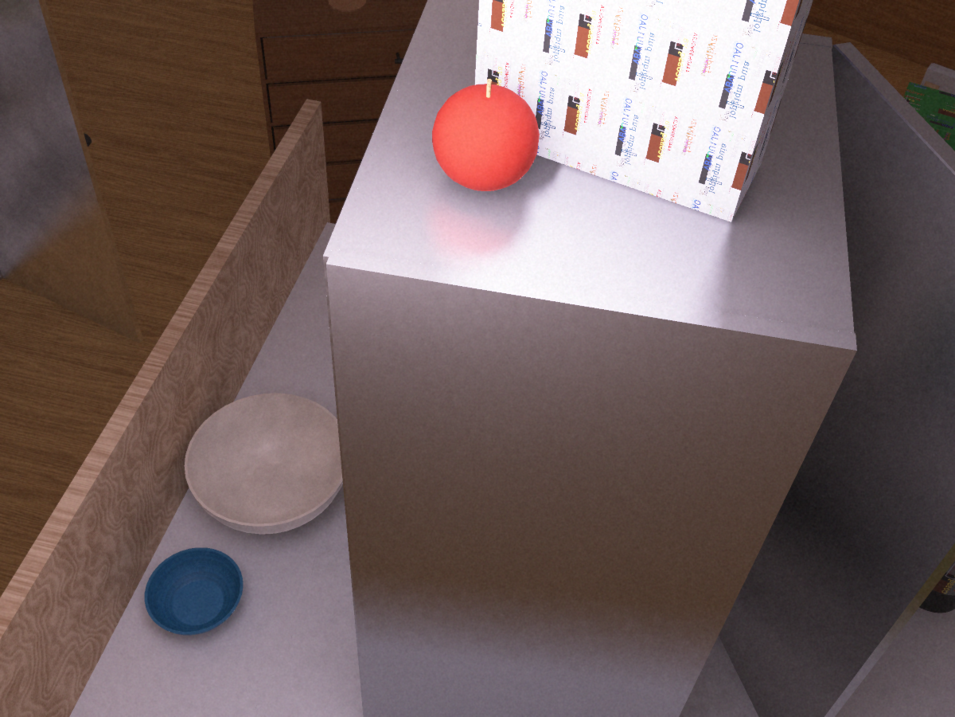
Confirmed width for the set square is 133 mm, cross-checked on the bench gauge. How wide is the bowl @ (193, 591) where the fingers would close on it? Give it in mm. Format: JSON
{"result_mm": 101}
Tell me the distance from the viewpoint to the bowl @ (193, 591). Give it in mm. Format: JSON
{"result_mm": 1119}
